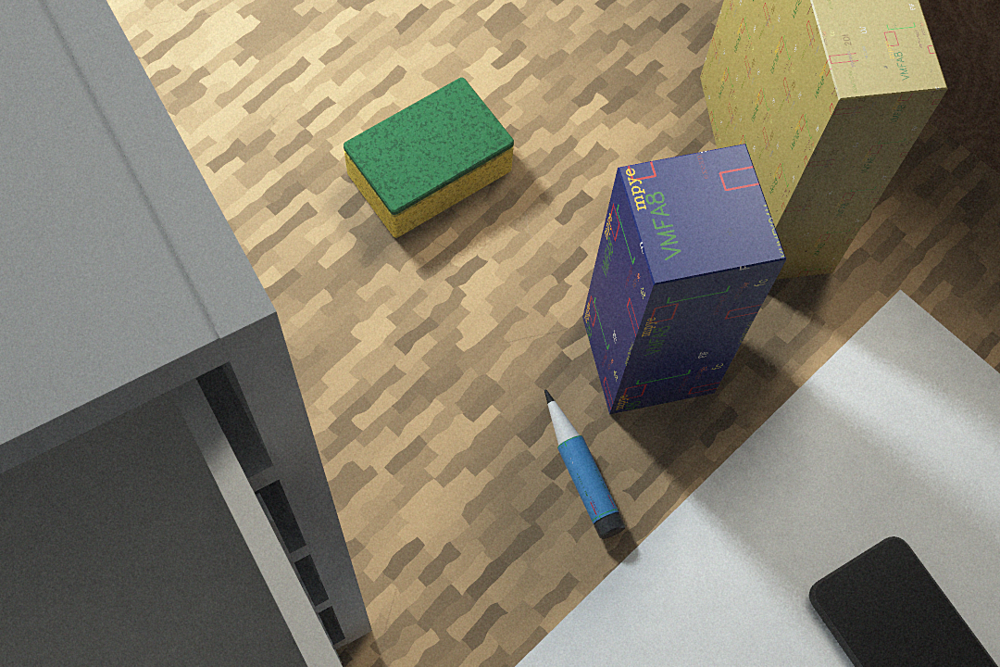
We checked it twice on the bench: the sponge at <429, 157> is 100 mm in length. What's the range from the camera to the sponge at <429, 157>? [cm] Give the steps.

Actual size = 10.0 cm (your figure)
Opposite edges: (363, 194), (494, 117)
Size in the image = √((494 − 363)² + (194 − 117)²) = 152 px
Focal length ≈ 1290 px
Depth = focal length × actual size ÷ size in the image = 1290 × 10.0 ÷ 152 = 84.9 cm
